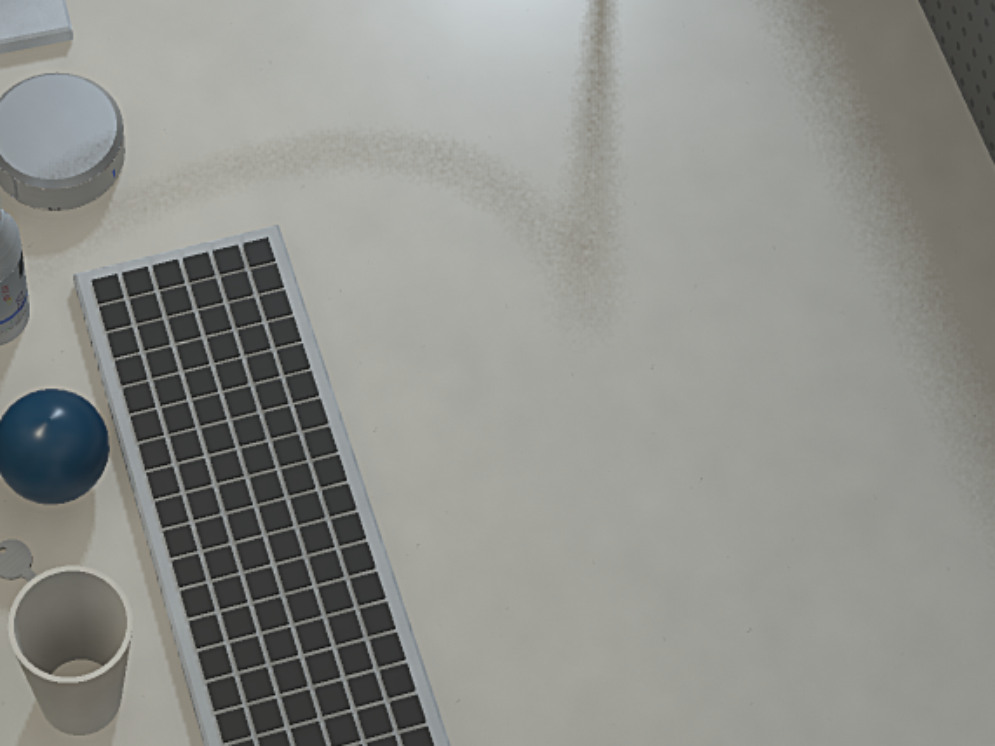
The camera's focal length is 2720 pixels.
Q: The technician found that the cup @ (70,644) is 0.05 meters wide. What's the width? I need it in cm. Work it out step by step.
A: Physical span = 5.0 cm (from the question)
Answer: 5.0 cm
